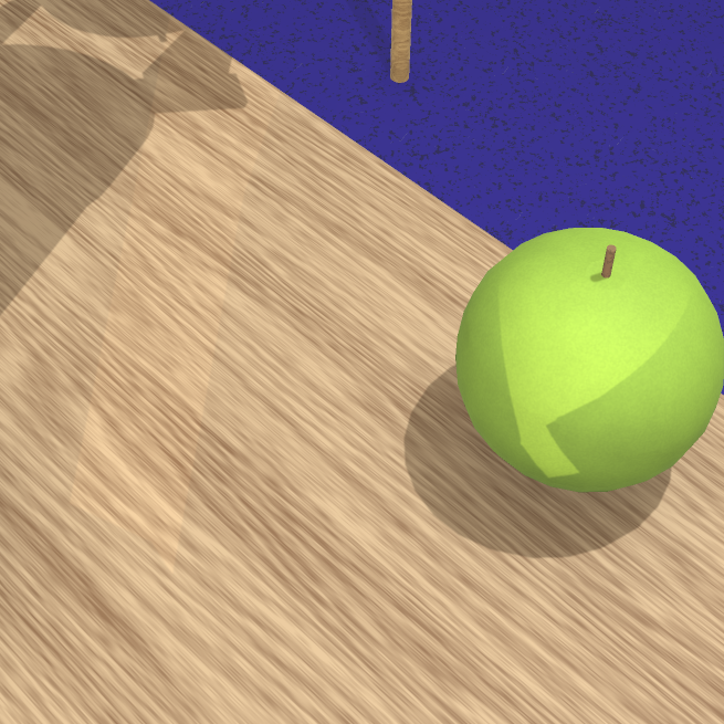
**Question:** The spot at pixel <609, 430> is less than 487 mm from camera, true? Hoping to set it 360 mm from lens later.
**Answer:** yes

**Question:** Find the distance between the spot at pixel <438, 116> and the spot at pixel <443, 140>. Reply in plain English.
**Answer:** The direct distance between the spot at pixel <438, 116> and the spot at pixel <443, 140> works out to 53 mm.

